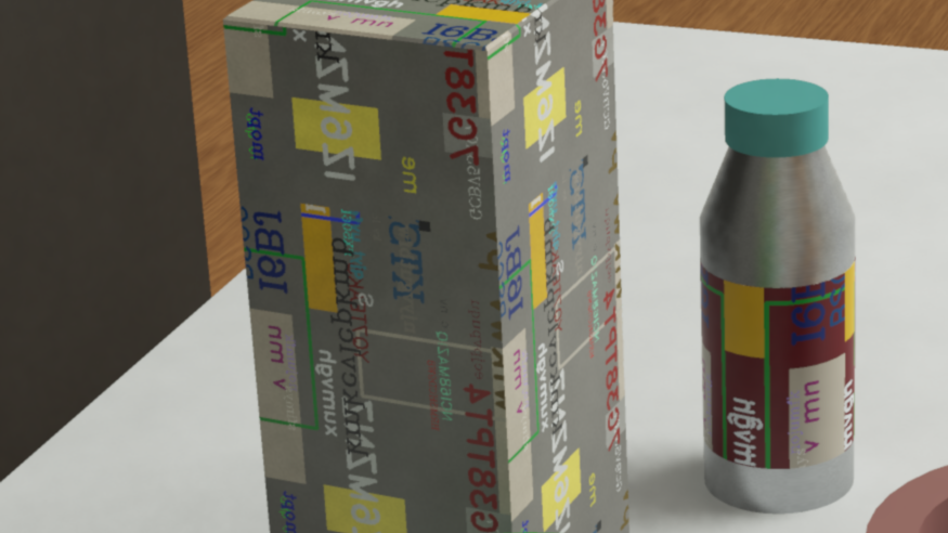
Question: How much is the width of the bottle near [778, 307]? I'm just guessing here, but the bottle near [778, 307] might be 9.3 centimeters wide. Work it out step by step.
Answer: Distance from the camera ≈ 82.5 cm
Endpoints: (701, 295), (855, 295)
Span in the image = 855 - 701 = 154 px
Focal length ≈ 2840 px
Real span = distance from the camera · span in the image / focal length = 82.5 · 154 / 2840 = 4.5 cm
